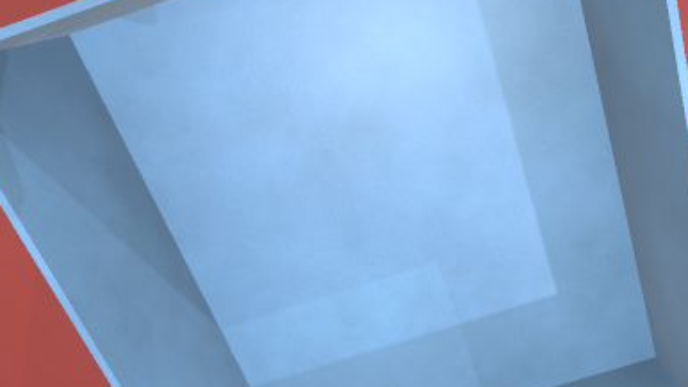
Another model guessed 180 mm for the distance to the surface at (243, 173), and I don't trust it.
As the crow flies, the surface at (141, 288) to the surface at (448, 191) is 110 mm.
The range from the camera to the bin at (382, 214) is 238 mm.
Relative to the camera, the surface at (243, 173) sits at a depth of 235 mm.
